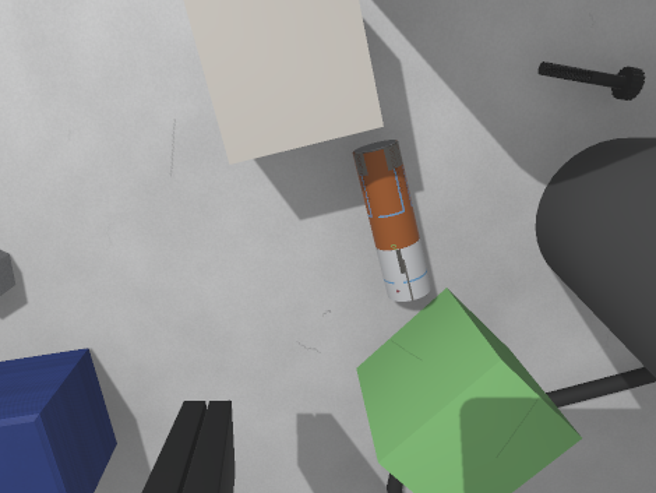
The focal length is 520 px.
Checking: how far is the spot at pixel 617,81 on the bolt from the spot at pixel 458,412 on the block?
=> 10.8cm
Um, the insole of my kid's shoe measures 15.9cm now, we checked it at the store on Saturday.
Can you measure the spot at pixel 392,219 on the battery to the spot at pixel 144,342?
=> 9.7cm
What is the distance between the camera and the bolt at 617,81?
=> 15.9cm
